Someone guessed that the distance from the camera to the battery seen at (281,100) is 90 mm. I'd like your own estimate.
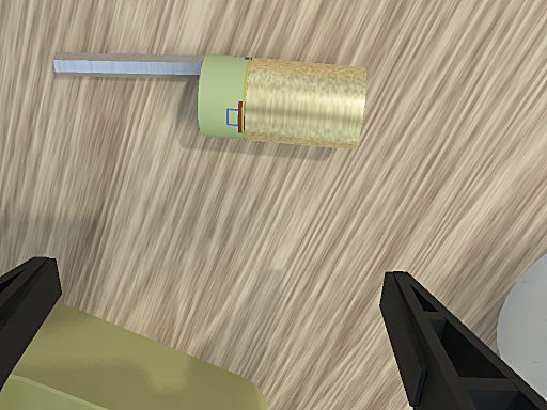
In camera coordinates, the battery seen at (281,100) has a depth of 143 mm.
